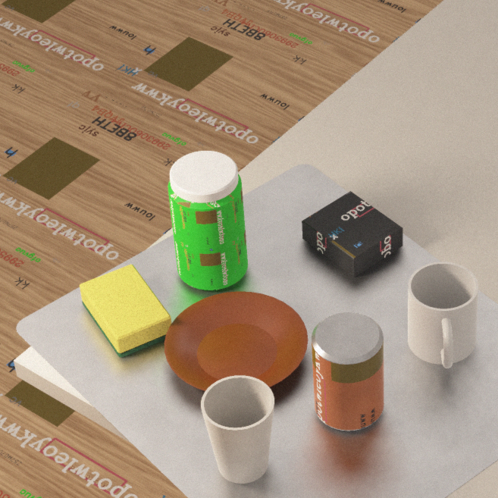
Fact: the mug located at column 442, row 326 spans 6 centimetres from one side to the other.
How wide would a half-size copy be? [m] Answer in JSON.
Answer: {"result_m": 0.03}
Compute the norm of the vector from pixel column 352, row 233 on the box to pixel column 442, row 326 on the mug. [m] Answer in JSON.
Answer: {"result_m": 0.18}
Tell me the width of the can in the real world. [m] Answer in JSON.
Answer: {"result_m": 0.06}
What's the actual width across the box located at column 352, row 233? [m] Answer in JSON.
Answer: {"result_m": 0.08}
